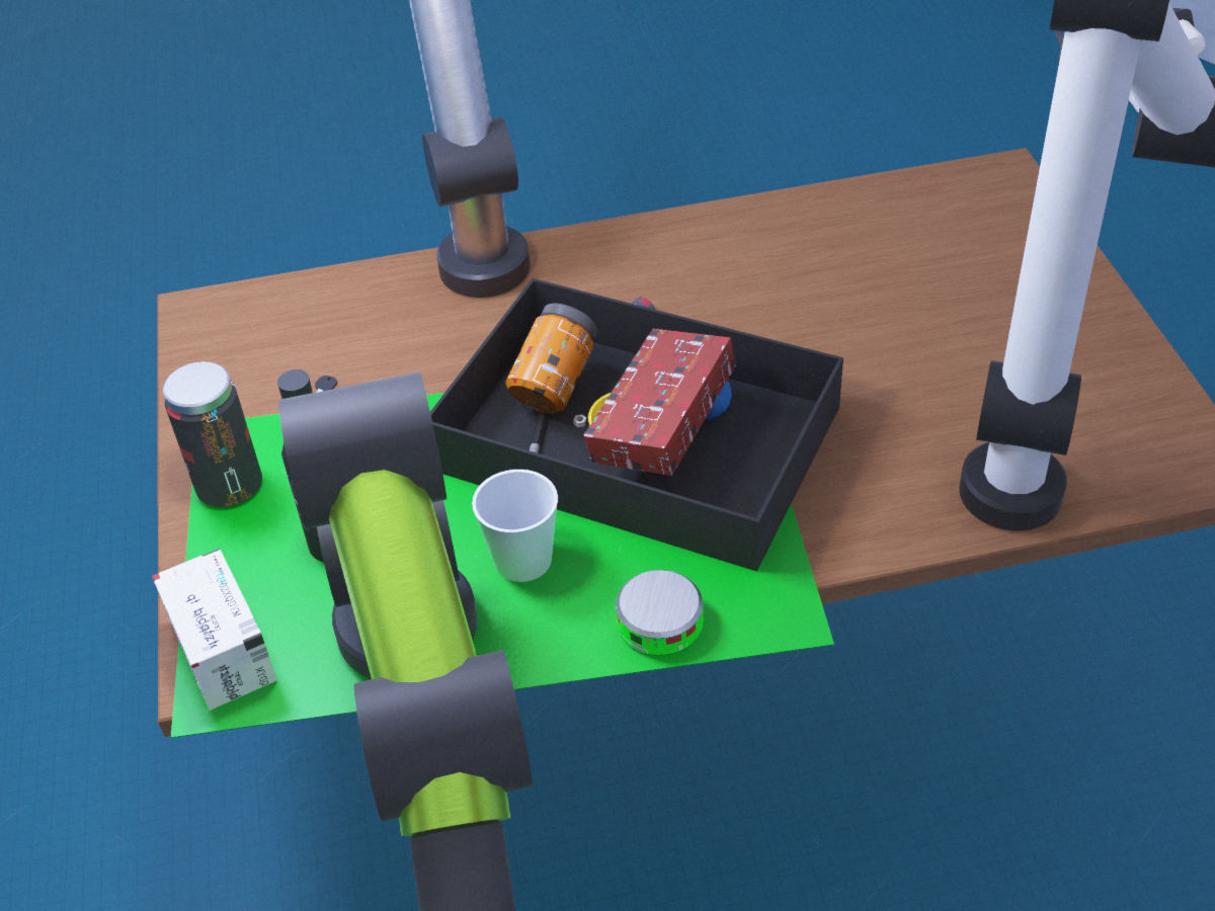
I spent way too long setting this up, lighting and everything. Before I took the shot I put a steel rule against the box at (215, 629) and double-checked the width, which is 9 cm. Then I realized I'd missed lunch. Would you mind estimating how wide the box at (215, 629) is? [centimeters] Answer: 9 cm wide.
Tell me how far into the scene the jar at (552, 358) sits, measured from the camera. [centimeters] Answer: It's 214 cm away.
